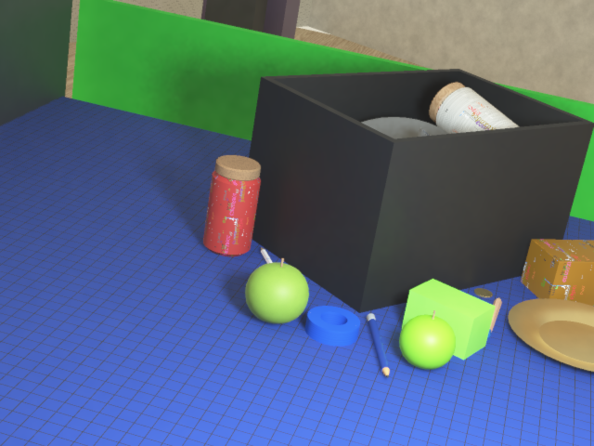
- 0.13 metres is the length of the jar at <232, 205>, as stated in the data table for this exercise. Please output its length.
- 0.13 metres
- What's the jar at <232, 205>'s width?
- about 0.06 metres
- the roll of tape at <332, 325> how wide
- about 0.06 metres
